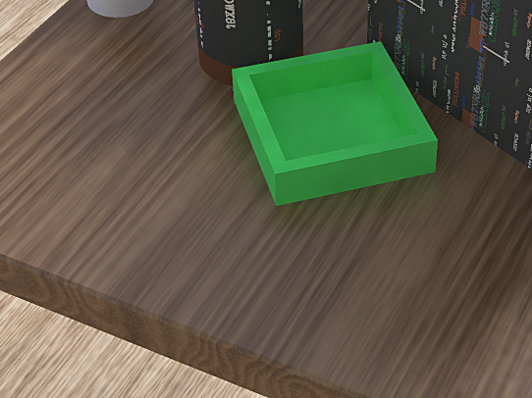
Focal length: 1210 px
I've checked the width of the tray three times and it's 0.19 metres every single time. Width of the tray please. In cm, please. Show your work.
Physical span ≈ 19.0 cm (as stated)
No estimate is needed, so the answer is 19.0 cm.
